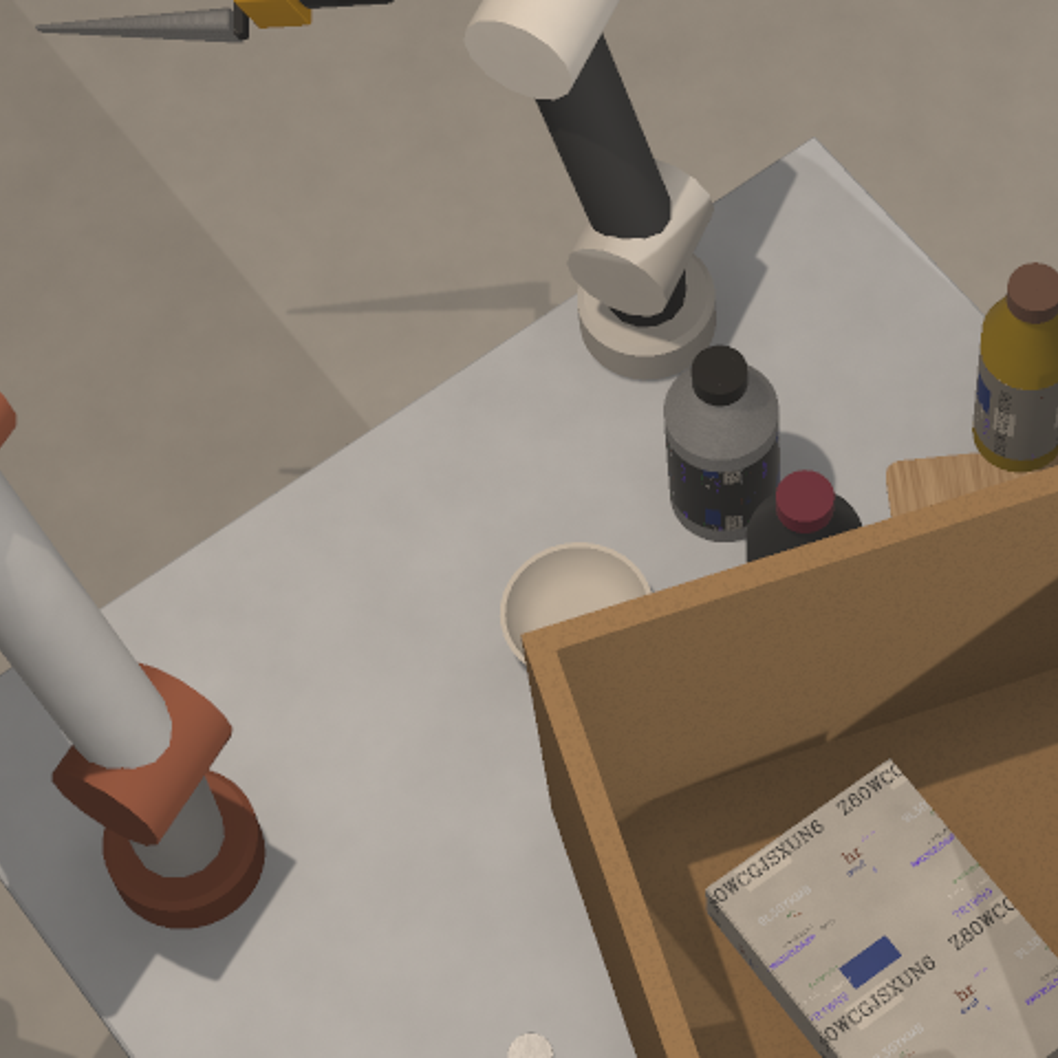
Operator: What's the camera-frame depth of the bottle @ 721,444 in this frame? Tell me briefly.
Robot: The camera is 177 cm from the bottle @ 721,444.
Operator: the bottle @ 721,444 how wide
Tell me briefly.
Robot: Maybe 6 cm.
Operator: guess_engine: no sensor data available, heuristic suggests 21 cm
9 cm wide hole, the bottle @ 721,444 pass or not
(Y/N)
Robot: Y
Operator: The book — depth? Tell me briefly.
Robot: Roughly 171 cm.
